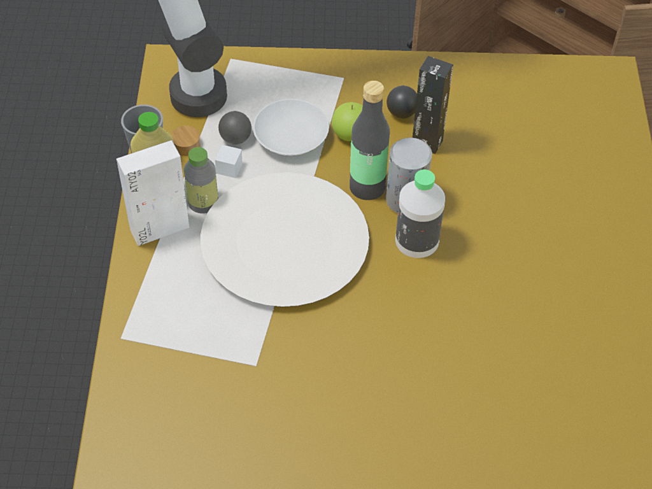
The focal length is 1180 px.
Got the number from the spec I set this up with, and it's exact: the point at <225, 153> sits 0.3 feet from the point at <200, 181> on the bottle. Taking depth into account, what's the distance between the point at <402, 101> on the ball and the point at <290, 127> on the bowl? It comes to 0.5 feet.
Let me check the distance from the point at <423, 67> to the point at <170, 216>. It comes to 1.2 feet.
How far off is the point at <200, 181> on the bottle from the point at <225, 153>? It comes to 0.3 feet.
